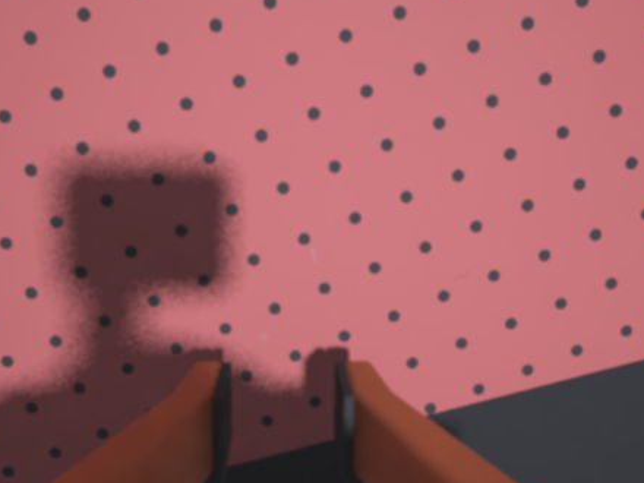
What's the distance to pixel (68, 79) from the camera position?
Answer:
Roughly 0.13 metres
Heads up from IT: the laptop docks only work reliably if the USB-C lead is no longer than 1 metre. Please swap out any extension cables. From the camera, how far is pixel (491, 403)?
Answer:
Roughly 0.153 metres
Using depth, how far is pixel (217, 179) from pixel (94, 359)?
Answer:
Roughly 0.063 metres
